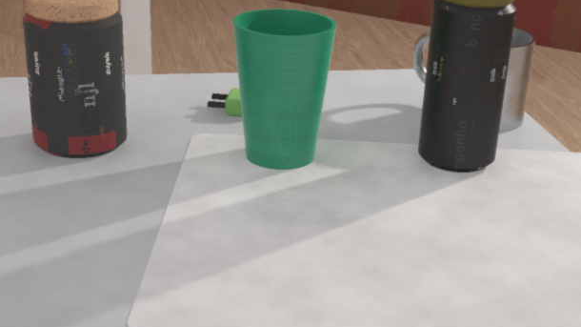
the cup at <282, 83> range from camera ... 784mm
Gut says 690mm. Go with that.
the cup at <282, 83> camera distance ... 784mm
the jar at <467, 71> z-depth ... 791mm
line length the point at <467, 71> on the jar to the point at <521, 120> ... 169mm
